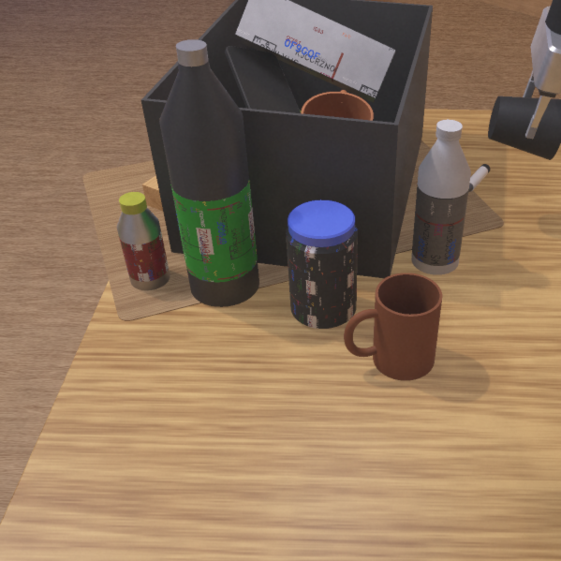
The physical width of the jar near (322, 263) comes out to 77mm.
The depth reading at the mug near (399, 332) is 743mm.
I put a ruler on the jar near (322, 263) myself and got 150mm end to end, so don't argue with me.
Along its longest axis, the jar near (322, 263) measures 150mm.
